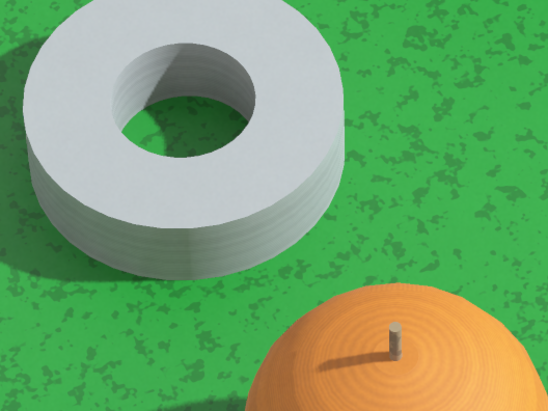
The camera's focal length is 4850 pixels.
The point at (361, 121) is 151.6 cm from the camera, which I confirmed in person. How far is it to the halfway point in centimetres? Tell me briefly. It works out to 75.8 cm.
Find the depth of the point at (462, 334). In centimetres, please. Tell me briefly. Depth: 137 cm.
